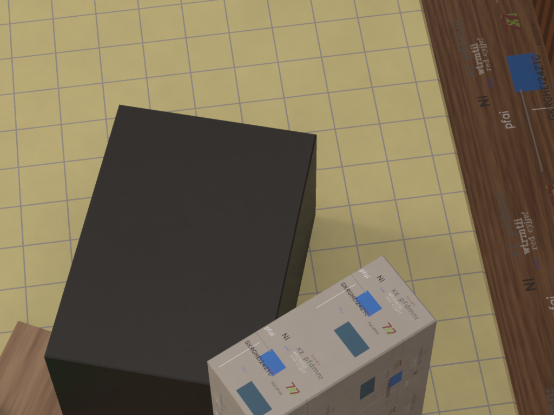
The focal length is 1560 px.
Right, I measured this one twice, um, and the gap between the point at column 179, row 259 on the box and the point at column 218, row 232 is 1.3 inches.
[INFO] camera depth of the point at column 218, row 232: 41.3 inches
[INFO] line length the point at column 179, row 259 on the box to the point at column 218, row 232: 1.3 inches
